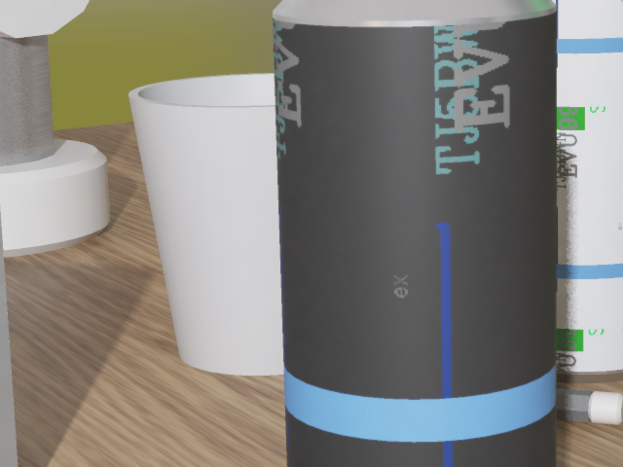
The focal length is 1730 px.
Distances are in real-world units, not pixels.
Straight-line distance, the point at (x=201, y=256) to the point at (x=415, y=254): 0.232 metres.
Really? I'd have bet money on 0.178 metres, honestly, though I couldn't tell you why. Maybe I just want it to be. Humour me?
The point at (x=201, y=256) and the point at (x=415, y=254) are 0.232 metres apart.
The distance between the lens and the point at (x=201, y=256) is 0.533 metres.
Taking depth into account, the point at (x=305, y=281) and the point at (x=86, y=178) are 0.423 metres apart.
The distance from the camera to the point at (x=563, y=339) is 0.518 metres.
